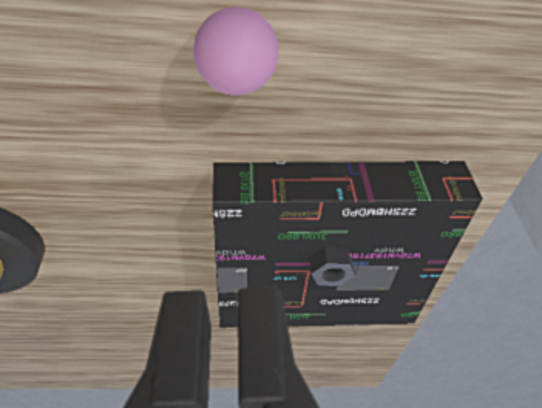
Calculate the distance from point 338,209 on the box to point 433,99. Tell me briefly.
Around 8.3 centimeters, point to point.
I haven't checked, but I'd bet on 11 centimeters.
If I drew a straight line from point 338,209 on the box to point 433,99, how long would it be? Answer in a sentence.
I get 8.3 centimeters.
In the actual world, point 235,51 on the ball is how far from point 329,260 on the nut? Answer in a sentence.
My estimate is 15.6 centimeters.
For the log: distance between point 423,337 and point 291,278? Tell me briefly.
Around 216.7 centimeters.
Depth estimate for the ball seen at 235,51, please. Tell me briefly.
20.3 centimeters, roughly.
